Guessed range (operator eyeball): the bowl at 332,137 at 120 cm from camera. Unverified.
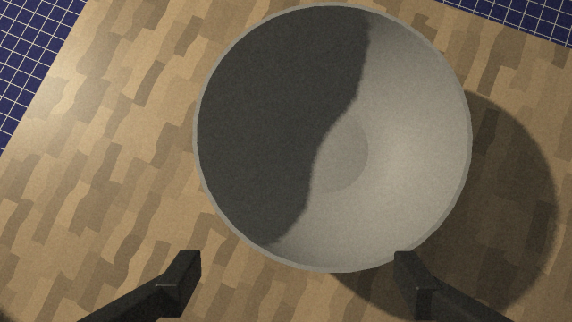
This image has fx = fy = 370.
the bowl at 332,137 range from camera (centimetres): 30.1
